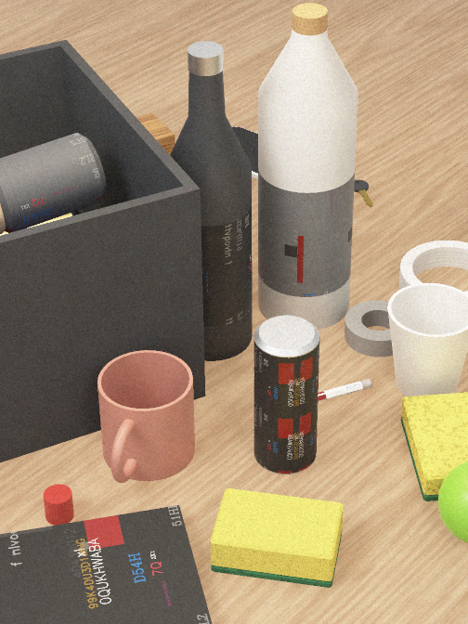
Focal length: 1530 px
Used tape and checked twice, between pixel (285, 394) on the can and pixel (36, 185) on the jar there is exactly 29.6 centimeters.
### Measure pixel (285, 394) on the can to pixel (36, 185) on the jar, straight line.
29.6 centimeters

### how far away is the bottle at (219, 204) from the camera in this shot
~133.9 centimeters

